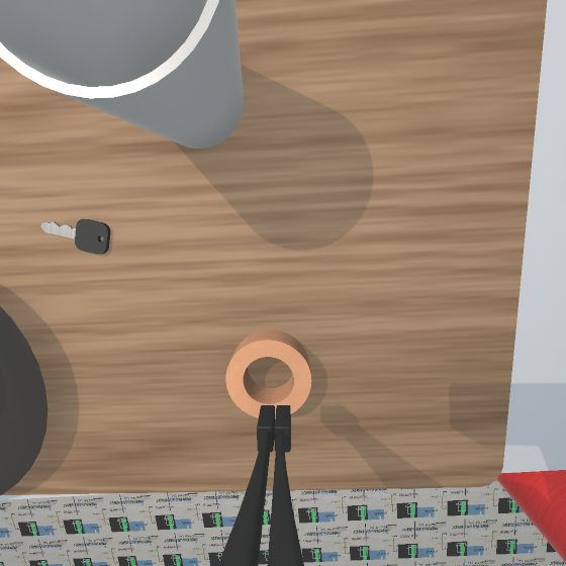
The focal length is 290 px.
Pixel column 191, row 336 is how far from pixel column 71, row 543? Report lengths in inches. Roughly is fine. approximately 69 inches
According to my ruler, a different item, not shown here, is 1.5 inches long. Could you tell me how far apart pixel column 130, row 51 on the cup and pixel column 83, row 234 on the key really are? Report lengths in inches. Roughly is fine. approximately 4 inches
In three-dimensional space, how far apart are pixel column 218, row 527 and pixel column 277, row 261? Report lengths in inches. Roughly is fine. approximately 59 inches
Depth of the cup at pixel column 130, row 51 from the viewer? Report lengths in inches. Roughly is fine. approximately 6 inches
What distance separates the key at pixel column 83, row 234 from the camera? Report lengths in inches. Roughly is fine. approximately 7 inches
